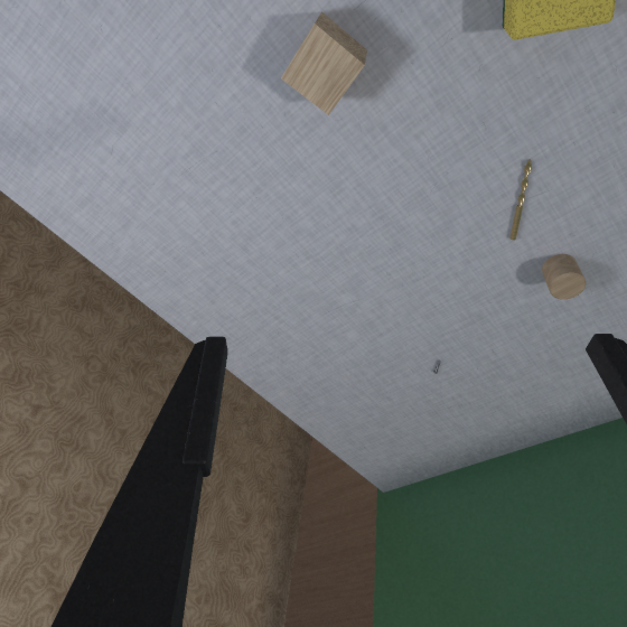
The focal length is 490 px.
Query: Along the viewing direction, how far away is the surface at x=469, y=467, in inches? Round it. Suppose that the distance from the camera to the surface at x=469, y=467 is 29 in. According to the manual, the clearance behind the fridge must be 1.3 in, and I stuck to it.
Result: 29 in from the camera.
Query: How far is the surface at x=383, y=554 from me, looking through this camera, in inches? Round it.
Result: Depth: 29 in.
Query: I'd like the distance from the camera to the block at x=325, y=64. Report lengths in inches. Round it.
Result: 14 in.
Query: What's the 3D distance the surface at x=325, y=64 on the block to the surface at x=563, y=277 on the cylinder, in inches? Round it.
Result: 12 in
